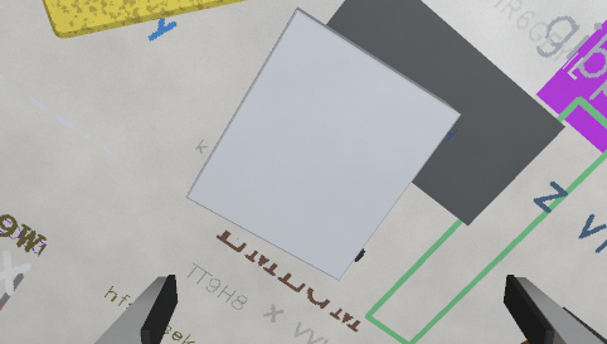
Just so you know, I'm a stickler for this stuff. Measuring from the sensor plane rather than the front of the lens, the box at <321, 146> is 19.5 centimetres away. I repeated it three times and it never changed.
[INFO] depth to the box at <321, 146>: 19.5 centimetres.
